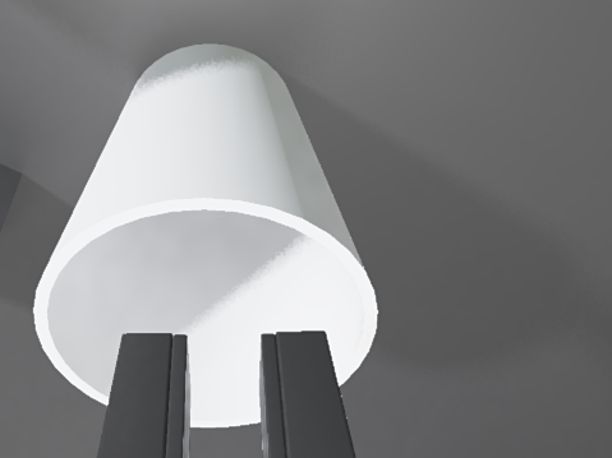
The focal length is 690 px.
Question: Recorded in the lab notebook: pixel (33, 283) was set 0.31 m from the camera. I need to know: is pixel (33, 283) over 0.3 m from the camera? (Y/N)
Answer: Y

